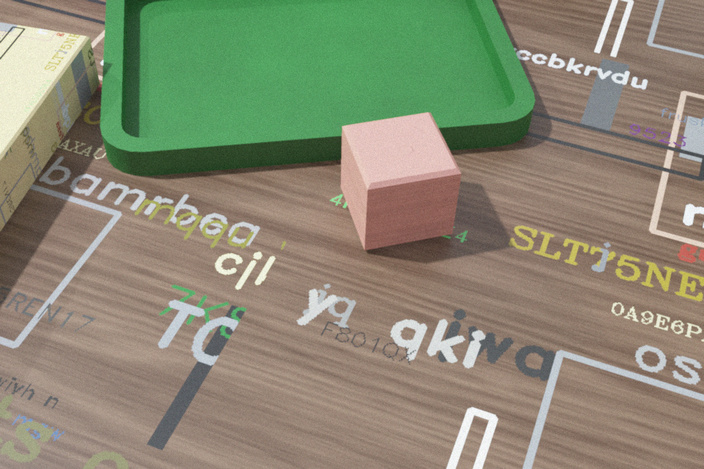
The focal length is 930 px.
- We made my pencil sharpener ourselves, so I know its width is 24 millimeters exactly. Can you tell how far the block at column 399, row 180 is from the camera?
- Maybe 276 millimeters.
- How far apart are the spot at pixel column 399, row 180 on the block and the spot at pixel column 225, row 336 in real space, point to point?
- I'd say 69 millimeters.
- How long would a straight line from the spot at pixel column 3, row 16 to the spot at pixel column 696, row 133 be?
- About 274 millimeters, straight-line.
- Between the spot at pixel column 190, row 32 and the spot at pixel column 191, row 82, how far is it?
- Approximately 32 millimeters.
